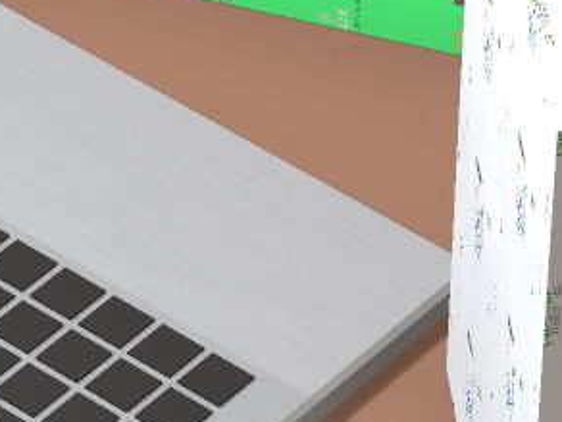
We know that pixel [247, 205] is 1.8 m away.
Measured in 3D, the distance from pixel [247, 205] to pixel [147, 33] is 0.11 m.
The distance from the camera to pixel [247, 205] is 1.8 m.
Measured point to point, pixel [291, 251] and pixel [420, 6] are 0.13 m apart.
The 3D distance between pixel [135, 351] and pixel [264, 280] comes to 0.06 m.
